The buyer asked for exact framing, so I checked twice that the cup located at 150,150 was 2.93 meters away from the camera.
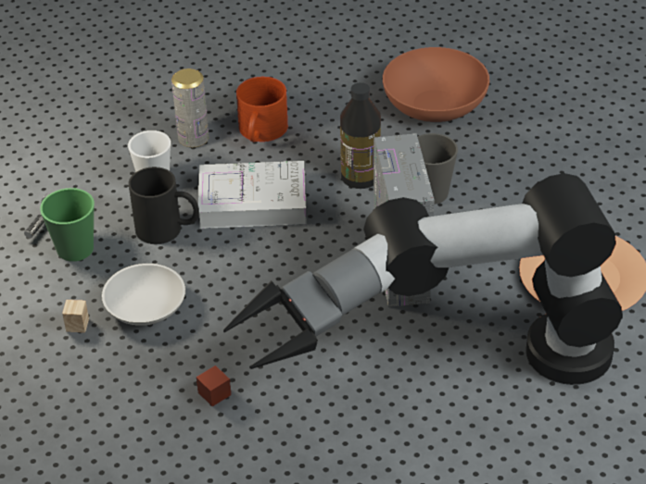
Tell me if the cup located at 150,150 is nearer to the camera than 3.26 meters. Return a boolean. true
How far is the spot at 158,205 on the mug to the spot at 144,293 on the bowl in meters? It comes to 0.17 meters.
